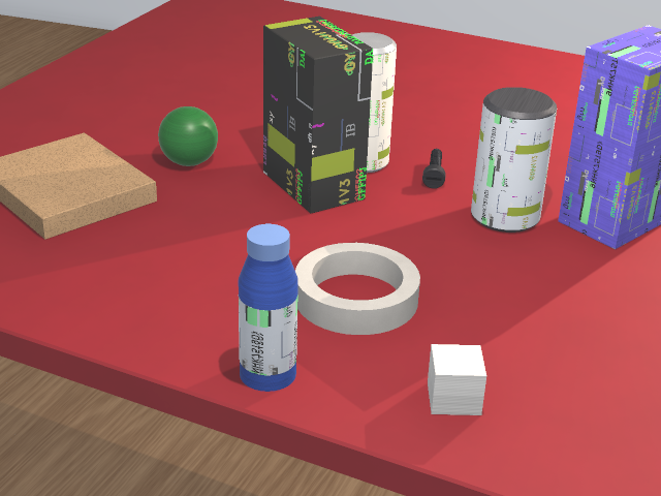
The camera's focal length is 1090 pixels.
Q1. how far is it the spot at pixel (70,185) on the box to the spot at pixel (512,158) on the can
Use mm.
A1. 412

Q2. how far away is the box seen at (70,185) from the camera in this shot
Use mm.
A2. 1023

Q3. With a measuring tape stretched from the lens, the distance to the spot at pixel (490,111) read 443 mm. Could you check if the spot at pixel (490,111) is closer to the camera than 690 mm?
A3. yes

